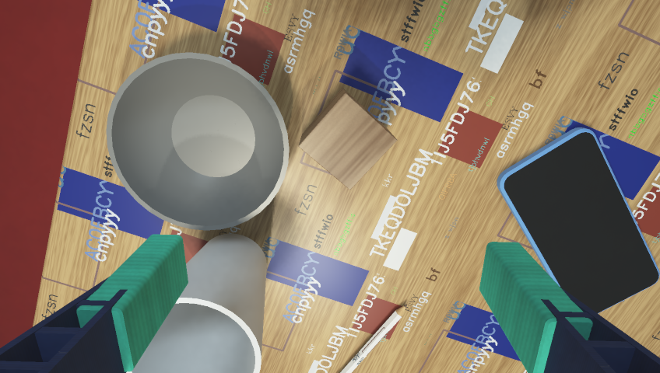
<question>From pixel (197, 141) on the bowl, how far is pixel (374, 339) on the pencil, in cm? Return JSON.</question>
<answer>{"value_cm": 19.8}</answer>
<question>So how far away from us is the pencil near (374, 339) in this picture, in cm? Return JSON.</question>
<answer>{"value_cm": 30.1}</answer>
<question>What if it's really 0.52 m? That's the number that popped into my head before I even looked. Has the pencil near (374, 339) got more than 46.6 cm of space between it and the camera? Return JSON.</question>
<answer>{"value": false}</answer>
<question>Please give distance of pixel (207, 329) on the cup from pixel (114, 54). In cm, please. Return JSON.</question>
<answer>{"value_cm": 18.5}</answer>
